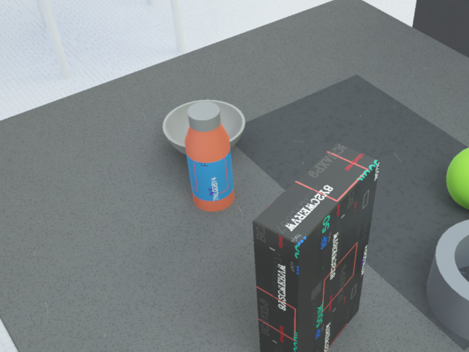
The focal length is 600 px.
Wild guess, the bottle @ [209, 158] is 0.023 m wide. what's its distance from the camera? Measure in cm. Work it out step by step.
Actual span ≈ 4.2 cm
Opposite edges: (187, 159), (230, 153)
Apparent span = √((230 - 187)² + (159 - 153)²) = 43 px
Depth = focal length · actual span / apparent span = 600 · 4.2 / 43 = 58.6 cm
